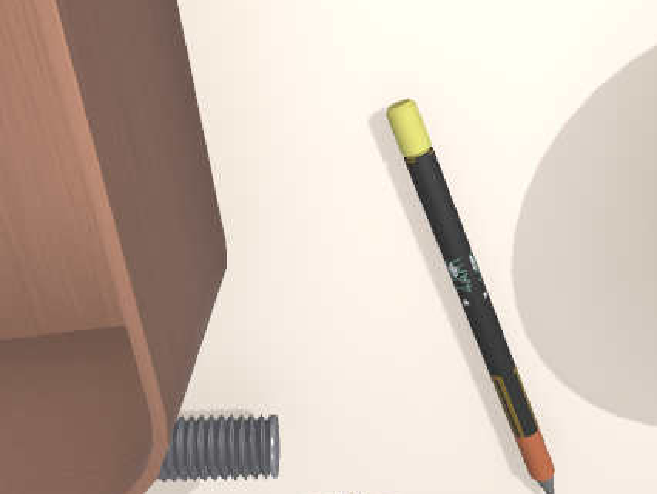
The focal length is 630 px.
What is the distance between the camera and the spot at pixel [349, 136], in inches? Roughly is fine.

~6 inches.

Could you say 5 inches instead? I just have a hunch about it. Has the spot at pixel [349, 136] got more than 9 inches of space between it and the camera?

No.

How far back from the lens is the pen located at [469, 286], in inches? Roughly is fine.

~6 inches.

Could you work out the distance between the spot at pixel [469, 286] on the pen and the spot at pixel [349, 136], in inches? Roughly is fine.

~2 inches.

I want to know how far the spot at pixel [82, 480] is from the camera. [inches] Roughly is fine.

~4 inches.

